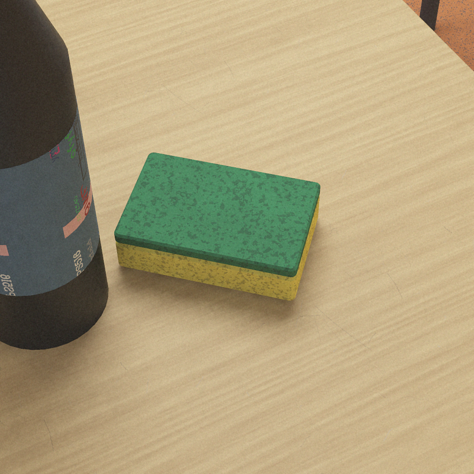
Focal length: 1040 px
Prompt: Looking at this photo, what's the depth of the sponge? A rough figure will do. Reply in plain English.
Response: 48 centimeters, roughly.

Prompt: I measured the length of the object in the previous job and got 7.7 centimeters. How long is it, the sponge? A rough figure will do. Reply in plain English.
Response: That's around 9 centimeters.

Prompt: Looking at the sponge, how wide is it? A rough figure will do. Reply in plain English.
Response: Around 6 centimeters, I'd say.

